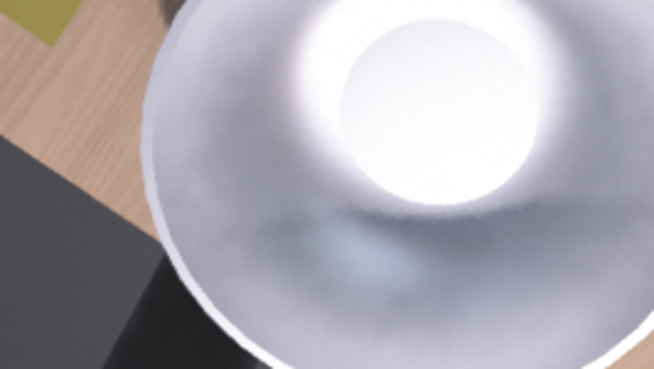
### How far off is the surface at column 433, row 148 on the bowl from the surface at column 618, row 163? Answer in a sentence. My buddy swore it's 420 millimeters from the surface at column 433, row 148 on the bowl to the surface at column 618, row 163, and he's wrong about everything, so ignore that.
The straight-line distance between the surface at column 433, row 148 on the bowl and the surface at column 618, row 163 is 57 millimeters.

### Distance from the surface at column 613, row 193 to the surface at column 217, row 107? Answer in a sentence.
The surface at column 217, row 107 and the surface at column 613, row 193 are 119 millimeters apart.

